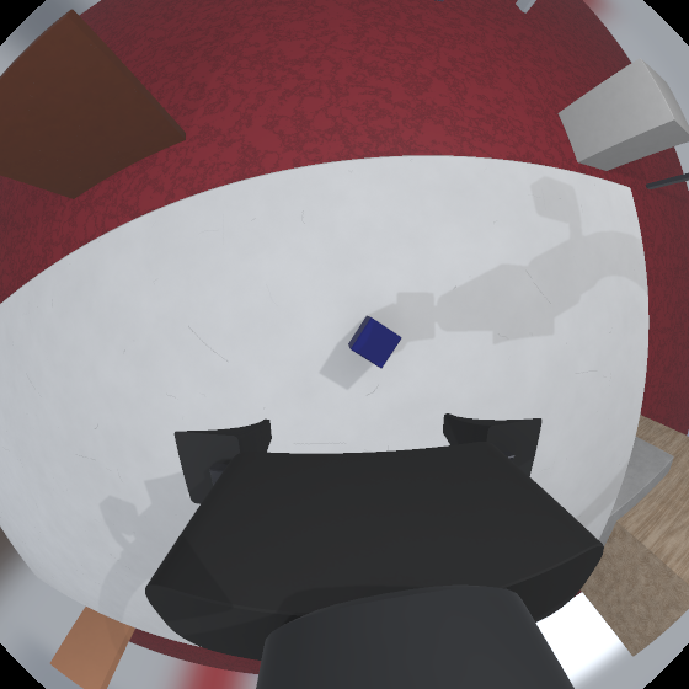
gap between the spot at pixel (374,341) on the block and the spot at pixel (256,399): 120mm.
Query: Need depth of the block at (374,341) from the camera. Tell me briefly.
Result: The camera is 215mm from the block at (374,341).
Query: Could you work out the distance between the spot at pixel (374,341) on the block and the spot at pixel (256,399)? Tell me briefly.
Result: Using the given value, 120mm.
